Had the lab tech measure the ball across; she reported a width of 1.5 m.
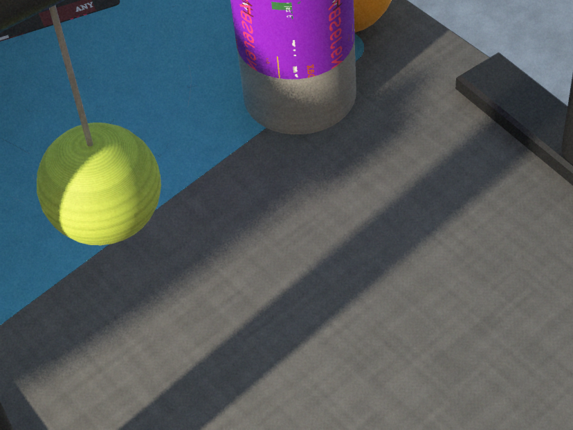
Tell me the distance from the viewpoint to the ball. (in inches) About 15.5 in from the camera.
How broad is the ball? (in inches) About 1.5 in, going by the photo. Is 1.5 m a typo?
